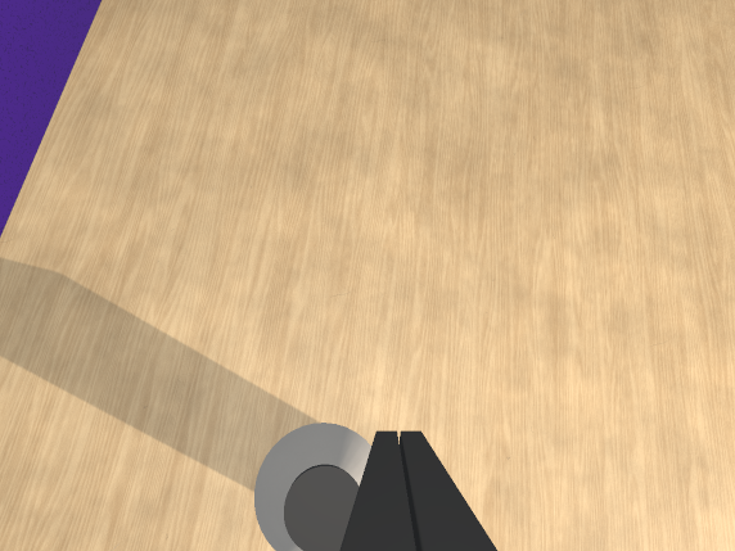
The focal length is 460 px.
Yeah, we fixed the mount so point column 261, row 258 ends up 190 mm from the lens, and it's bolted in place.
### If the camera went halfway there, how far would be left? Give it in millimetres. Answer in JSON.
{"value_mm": 95}

